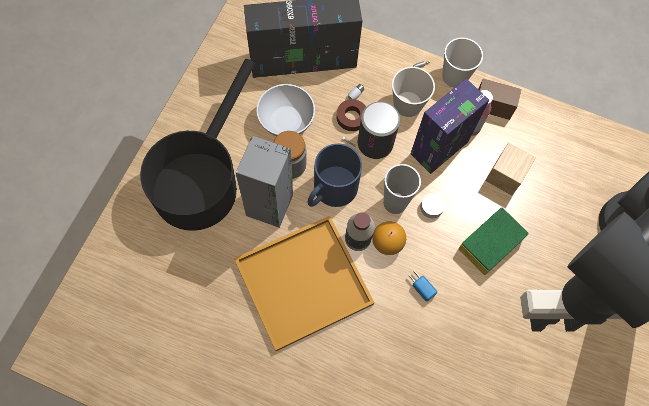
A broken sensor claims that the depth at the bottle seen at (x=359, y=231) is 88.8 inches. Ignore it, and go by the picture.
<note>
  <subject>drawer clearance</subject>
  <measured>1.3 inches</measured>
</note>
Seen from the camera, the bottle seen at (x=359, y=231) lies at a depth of 47.7 inches.
